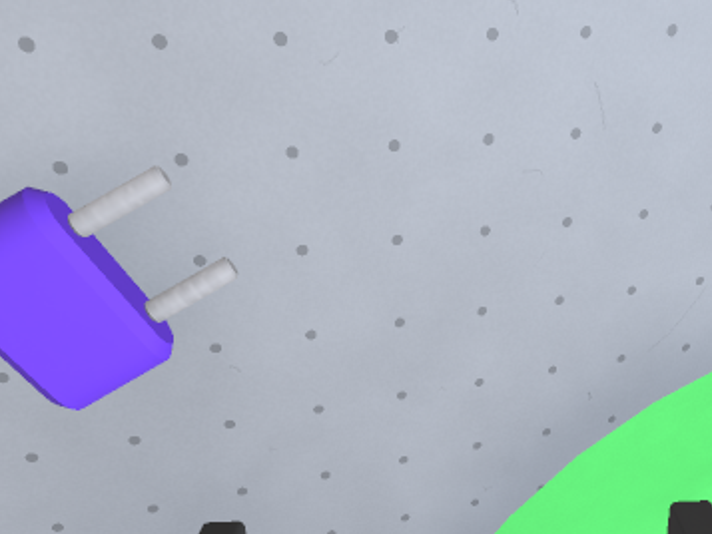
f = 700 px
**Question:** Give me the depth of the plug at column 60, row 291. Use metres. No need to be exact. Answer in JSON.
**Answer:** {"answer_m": 0.12}

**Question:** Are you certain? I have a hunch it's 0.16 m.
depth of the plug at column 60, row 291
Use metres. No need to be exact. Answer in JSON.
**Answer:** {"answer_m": 0.12}

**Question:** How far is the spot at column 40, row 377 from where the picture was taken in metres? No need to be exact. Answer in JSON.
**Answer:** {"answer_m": 0.13}

